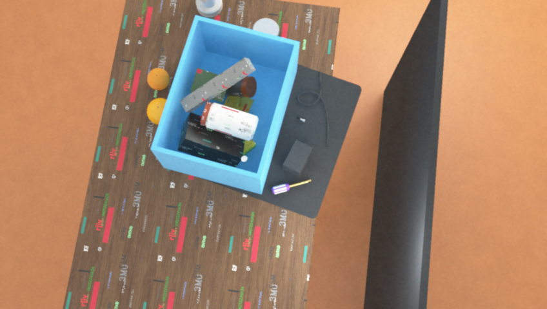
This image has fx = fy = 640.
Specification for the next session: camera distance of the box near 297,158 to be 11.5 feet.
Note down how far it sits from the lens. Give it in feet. 6
